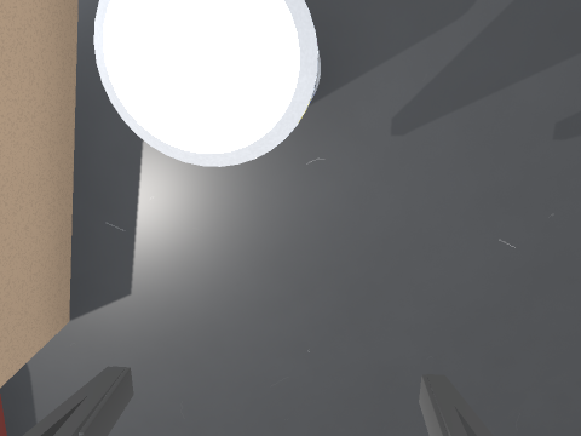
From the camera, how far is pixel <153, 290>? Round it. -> 27 cm
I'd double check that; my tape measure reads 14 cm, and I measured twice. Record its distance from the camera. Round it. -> 14 cm
